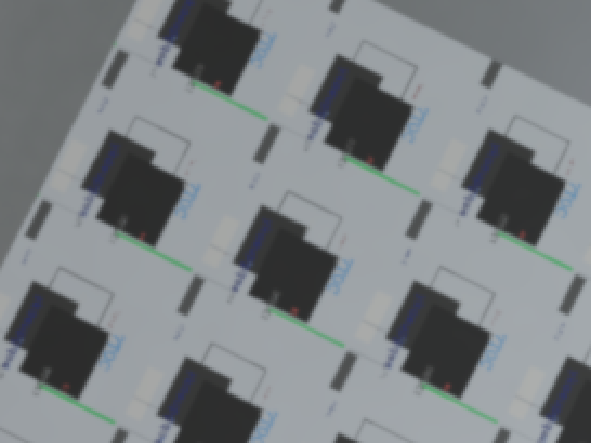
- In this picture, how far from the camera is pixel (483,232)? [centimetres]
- 98.9 centimeters.
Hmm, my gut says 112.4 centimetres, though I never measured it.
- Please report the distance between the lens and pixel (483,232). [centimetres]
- 98.9 centimeters.
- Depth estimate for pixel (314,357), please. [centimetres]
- 98.5 centimeters.
